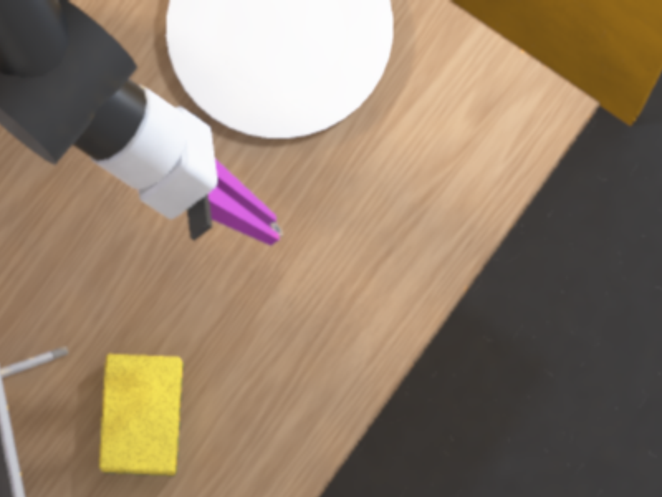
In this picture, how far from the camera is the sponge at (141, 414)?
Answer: Around 7.1 ft
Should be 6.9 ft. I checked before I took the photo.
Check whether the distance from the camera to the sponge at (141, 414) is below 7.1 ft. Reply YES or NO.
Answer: YES
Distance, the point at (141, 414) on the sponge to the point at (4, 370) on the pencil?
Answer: Around 0.4 ft
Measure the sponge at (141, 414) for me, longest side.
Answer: Around 0.3 ft
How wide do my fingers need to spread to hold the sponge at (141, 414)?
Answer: Around 0.2 ft
